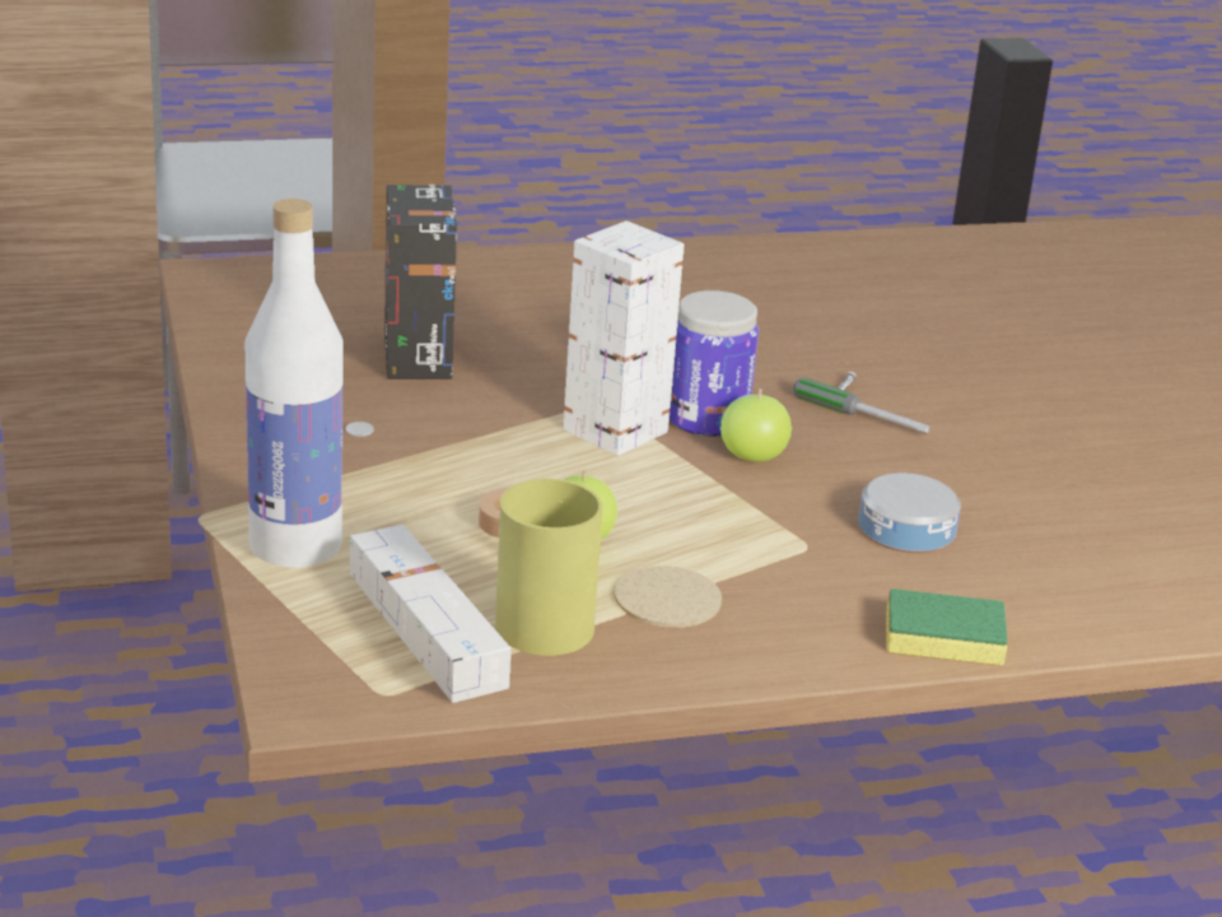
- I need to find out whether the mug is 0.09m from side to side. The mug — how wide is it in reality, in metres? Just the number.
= 0.08
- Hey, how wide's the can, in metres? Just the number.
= 0.08
